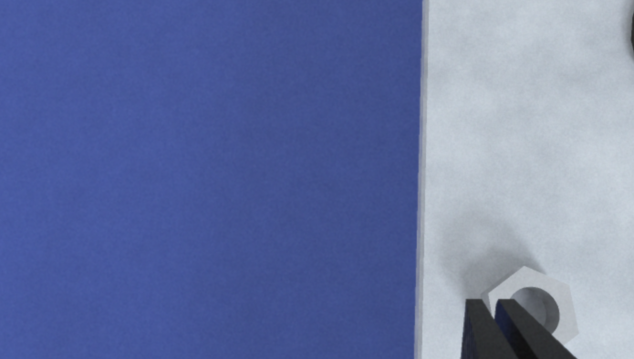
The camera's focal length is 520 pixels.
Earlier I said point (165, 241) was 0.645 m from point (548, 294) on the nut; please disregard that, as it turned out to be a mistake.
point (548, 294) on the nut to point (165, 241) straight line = 0.823 m.
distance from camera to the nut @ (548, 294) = 0.247 m.
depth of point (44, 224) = 1.004 m.
